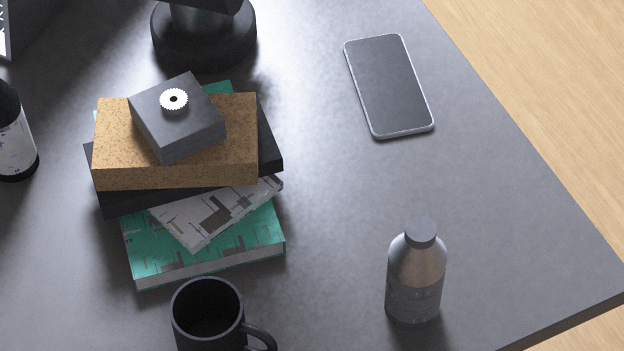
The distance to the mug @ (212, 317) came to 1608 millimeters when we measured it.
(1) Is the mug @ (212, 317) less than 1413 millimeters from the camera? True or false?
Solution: False
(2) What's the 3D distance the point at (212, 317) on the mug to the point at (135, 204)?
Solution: 204 millimeters
